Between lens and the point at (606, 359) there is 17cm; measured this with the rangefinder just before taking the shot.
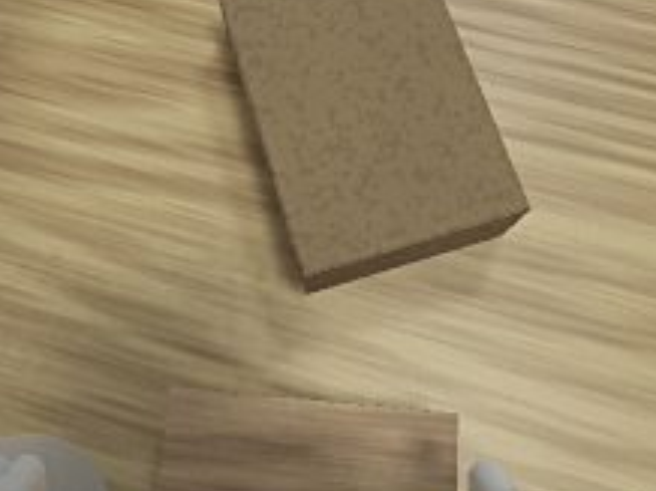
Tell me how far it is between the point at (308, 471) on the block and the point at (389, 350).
4cm

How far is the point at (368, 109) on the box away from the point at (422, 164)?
2cm

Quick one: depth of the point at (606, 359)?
17cm

